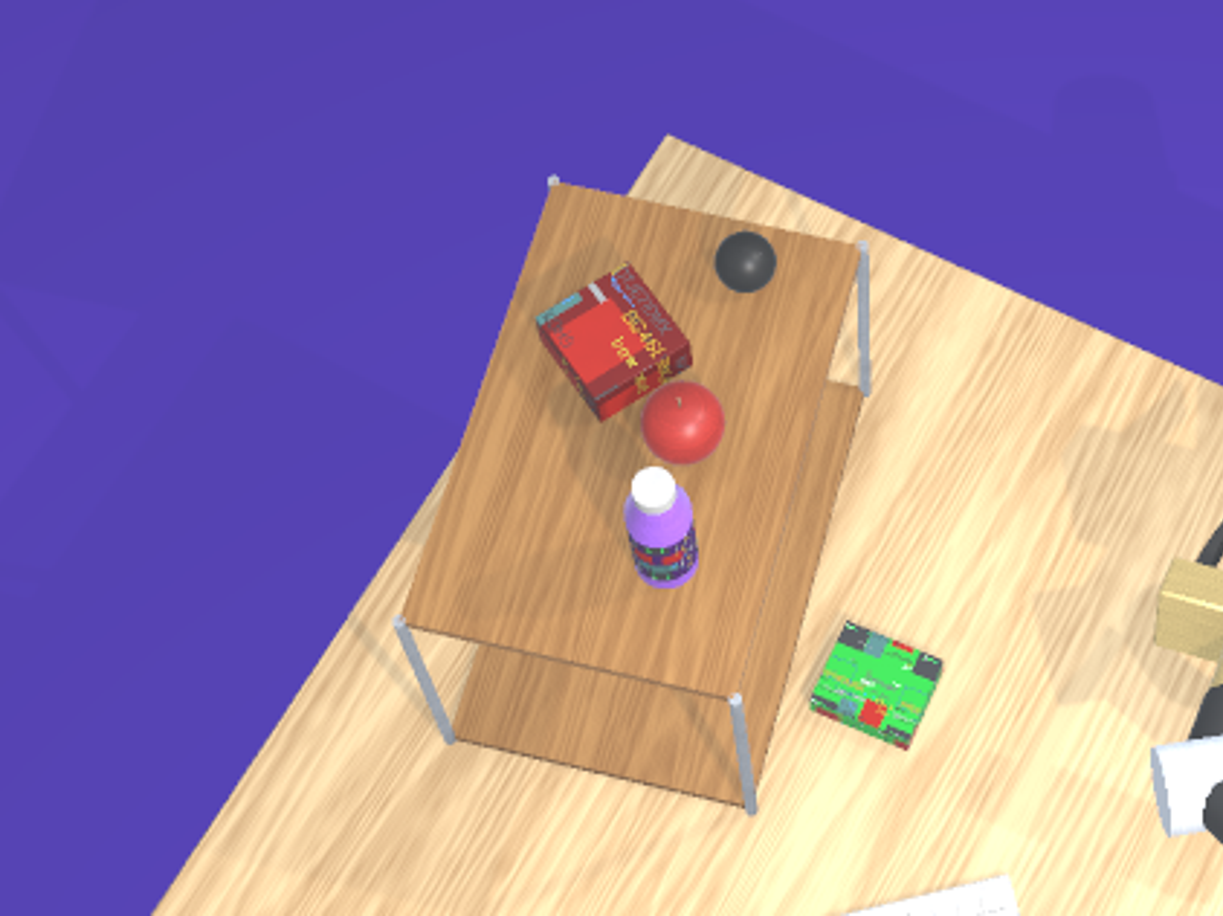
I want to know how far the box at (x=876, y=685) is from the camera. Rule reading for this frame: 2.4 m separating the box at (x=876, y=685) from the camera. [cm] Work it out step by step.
Depth = 240.0 cm (from the question)
There's nothing to calculate: the depth is 240.0 cm.
